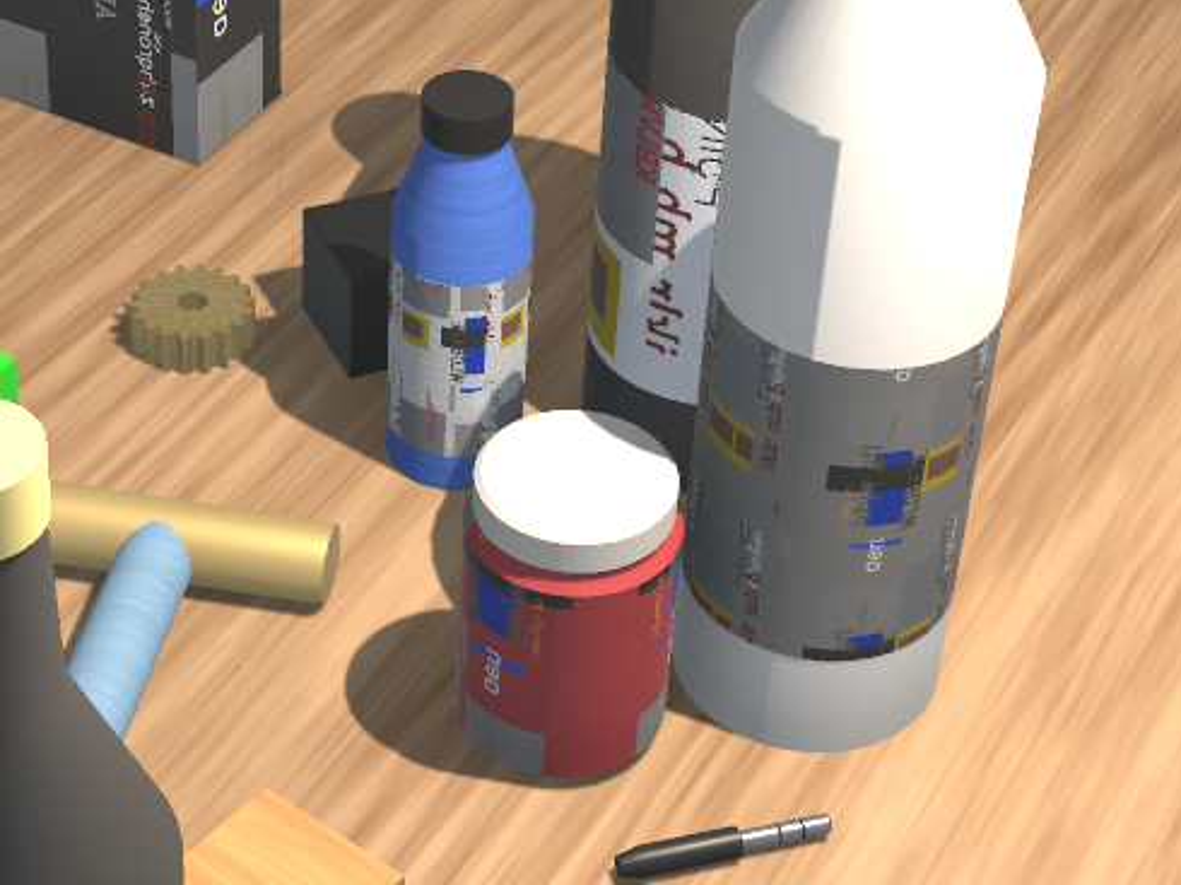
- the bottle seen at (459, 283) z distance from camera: 96.7 cm.
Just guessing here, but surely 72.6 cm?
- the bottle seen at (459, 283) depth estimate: 96.7 cm.
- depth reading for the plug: 88.9 cm.
